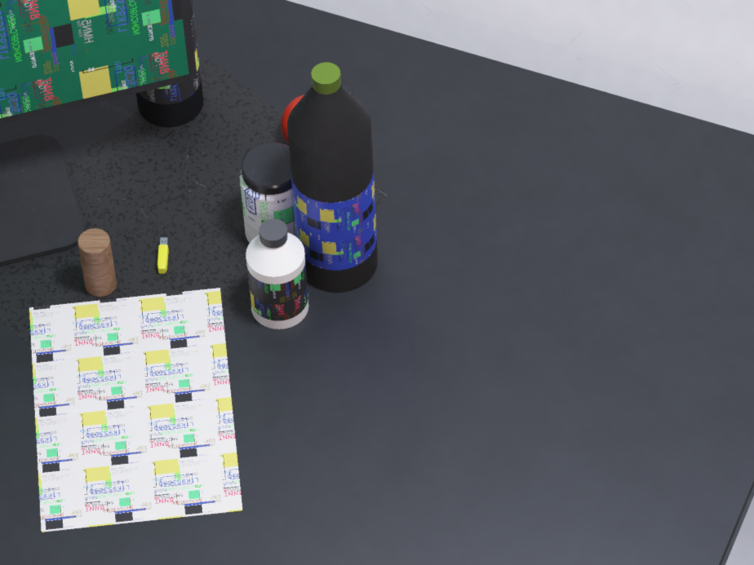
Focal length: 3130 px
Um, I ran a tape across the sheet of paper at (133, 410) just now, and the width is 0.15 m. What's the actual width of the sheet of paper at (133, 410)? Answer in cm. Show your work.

Real span = 15.0 cm (given)
No estimate is needed, so the answer is 15.0 cm.
